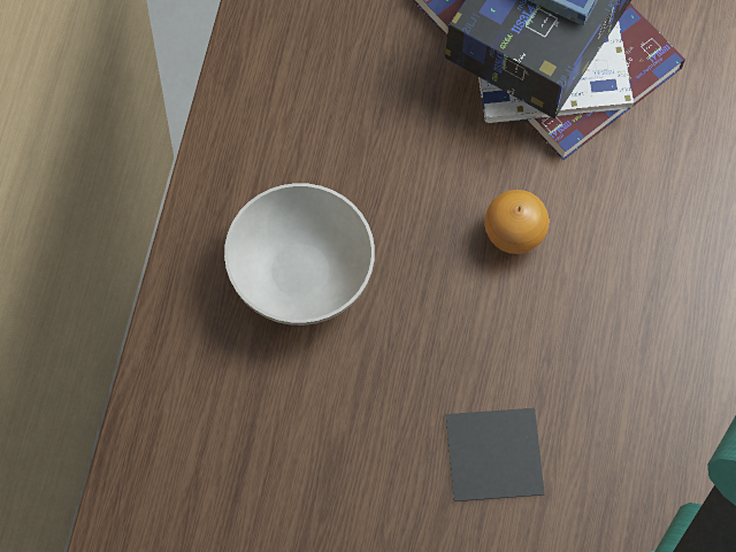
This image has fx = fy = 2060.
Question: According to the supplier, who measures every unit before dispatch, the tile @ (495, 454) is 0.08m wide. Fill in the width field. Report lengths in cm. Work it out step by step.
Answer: Real size ~ 8.0 cm (your figure)
There's nothing to calculate: the width is 8.0 cm.
